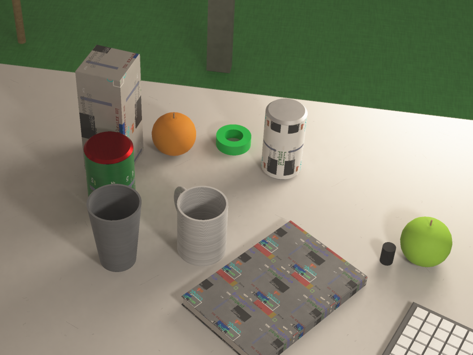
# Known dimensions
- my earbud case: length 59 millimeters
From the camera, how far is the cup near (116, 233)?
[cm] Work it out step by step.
Physical size ~ 12.9 cm
Edge pixels: (113, 183), (113, 271)
Apparent size = 271 - 183 = 88 px
Focal length ~ 870 px
Depth = focal length * physical size / apparent size = 870 * 12.9 / 88 = 127.5 cm
